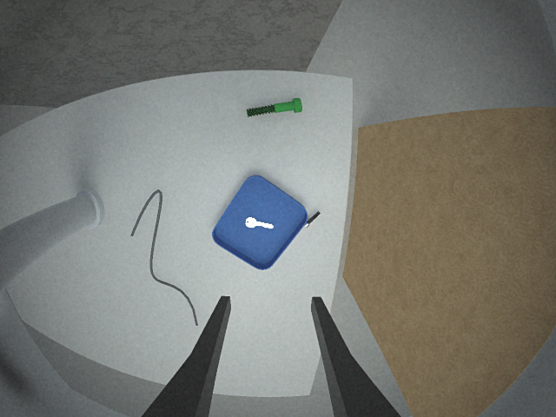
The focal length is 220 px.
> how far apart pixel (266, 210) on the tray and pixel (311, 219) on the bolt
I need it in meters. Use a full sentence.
Measured point to point, pixel (266, 210) on the tray and pixel (311, 219) on the bolt are 0.08 m apart.
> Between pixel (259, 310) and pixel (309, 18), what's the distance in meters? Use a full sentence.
Measured point to point, pixel (259, 310) and pixel (309, 18) are 0.75 m apart.
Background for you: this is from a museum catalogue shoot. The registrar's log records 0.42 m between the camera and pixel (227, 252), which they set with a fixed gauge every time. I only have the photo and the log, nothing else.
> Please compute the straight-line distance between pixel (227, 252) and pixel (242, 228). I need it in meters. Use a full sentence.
A string stretched from pixel (227, 252) to pixel (242, 228) would measure 0.06 m.
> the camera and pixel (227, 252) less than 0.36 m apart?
No.
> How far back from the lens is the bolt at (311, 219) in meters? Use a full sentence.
The distance between the lens and the bolt at (311, 219) is 0.4 m.
